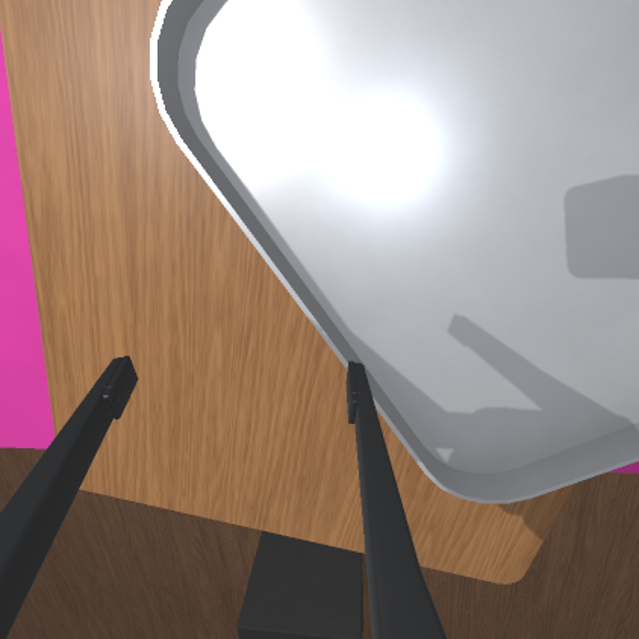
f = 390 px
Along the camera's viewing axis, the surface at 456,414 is 22.2 centimetres out.
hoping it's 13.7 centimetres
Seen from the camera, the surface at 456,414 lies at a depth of 22.2 centimetres.
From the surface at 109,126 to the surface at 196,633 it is 262.4 centimetres.
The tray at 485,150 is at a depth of 16.2 centimetres.
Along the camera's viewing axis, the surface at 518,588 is 168 centimetres out.
